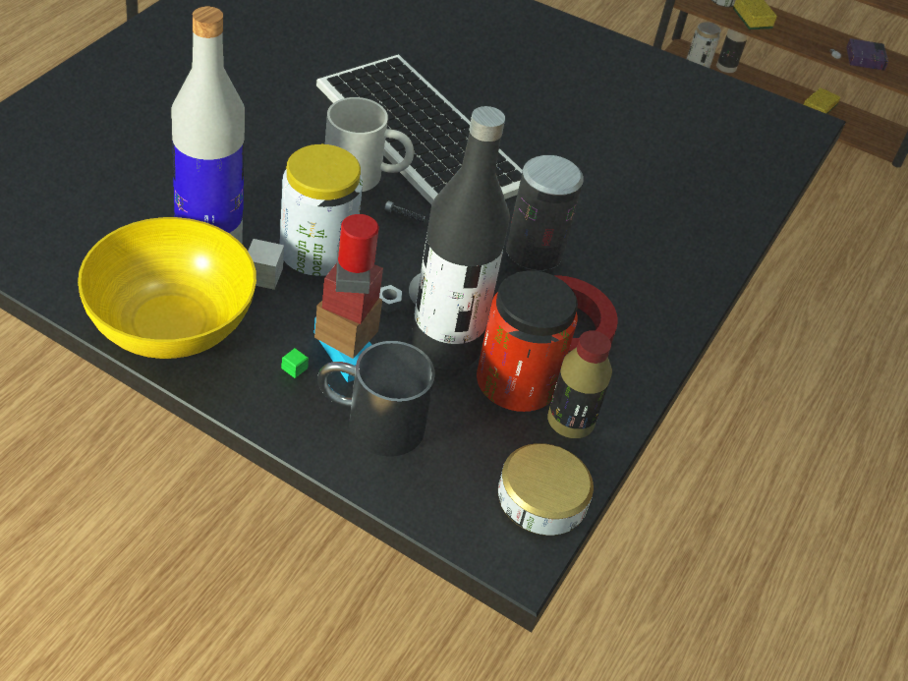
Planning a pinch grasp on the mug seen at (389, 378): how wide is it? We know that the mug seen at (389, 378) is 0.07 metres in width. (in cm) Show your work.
Physical size: about 7.0 cm (given)
No estimate is needed, so the answer is 7.0 cm.
